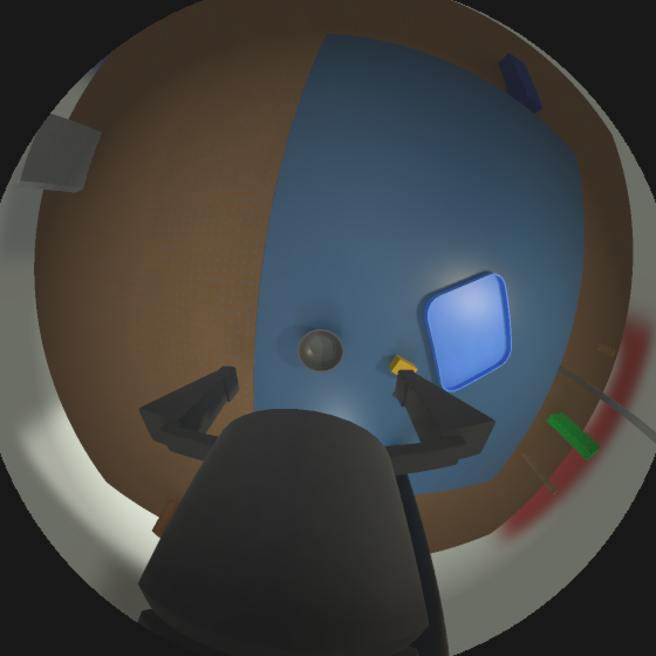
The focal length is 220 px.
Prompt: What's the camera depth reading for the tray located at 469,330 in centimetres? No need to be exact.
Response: The z-distance from the camera to the tray located at 469,330 is 44 centimeters.

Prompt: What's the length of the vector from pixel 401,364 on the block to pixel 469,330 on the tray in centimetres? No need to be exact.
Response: The distance from pixel 401,364 on the block to pixel 469,330 on the tray is 19 centimeters.

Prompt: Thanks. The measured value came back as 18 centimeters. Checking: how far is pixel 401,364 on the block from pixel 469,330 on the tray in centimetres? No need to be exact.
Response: As the crow flies, pixel 401,364 on the block to pixel 469,330 on the tray is 18 centimeters.

